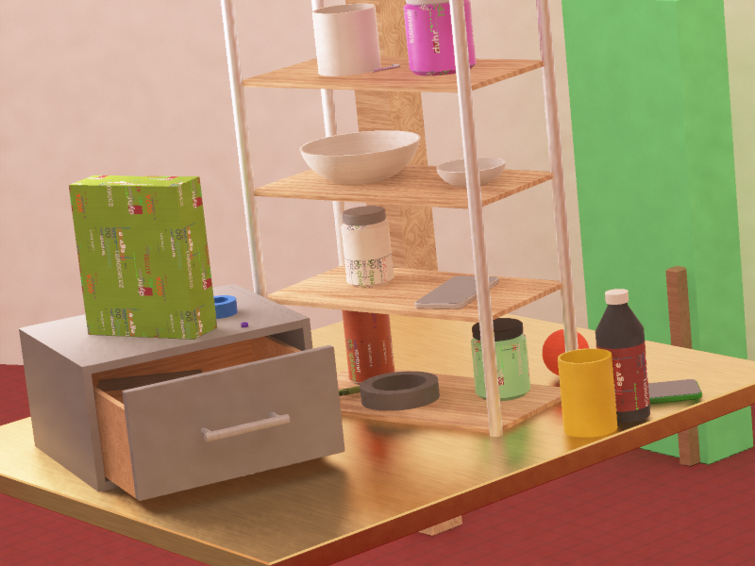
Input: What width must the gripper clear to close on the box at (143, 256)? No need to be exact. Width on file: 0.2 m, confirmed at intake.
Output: 0.2 m
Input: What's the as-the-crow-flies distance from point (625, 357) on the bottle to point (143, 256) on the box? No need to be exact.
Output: I get 0.7 m.
